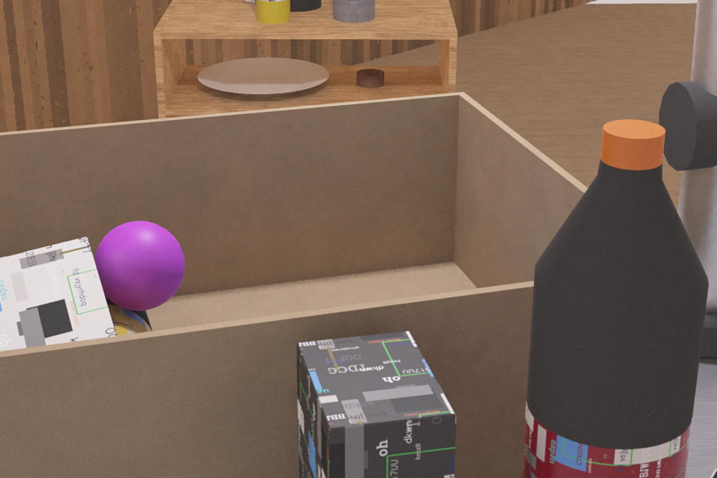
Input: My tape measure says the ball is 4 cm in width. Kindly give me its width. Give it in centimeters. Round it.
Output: 4 cm
